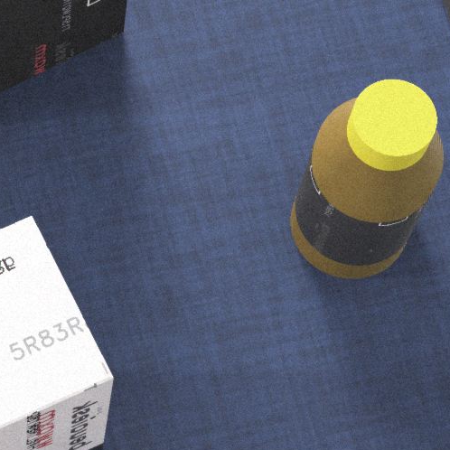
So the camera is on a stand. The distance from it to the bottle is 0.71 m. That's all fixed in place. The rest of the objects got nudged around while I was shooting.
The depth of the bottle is 0.71 m.
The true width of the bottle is 0.046 m.
